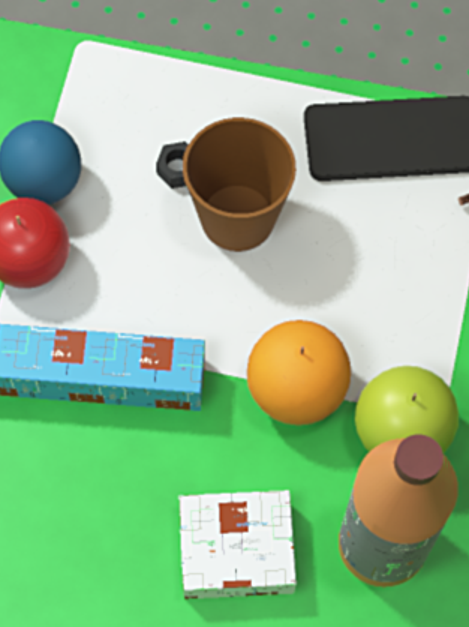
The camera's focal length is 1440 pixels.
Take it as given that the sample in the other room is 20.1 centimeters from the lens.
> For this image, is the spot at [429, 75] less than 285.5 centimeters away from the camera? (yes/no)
Yes
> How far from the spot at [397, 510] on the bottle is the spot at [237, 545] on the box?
16.6 centimeters
